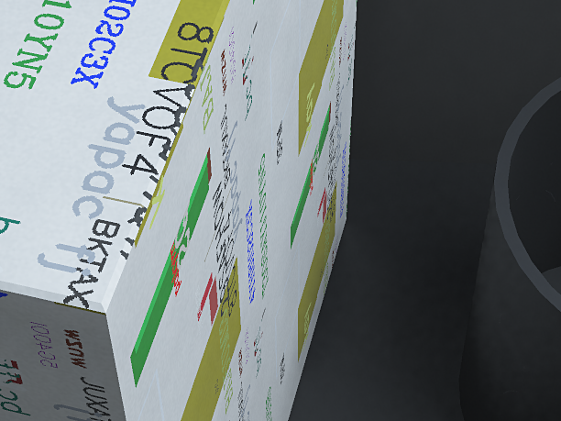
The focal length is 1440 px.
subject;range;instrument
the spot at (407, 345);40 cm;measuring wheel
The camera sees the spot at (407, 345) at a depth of 40 cm.
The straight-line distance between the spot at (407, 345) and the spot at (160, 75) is 21 cm.
